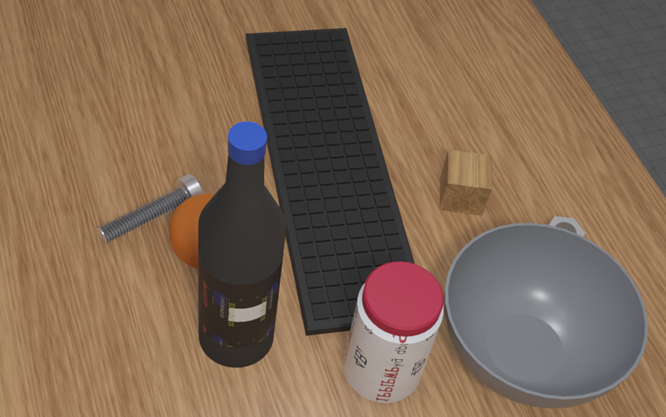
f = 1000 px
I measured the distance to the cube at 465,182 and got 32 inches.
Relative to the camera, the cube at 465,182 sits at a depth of 32 inches.
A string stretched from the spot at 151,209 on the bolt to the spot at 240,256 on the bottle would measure 7.4 inches.
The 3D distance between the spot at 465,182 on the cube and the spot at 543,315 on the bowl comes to 4.8 inches.
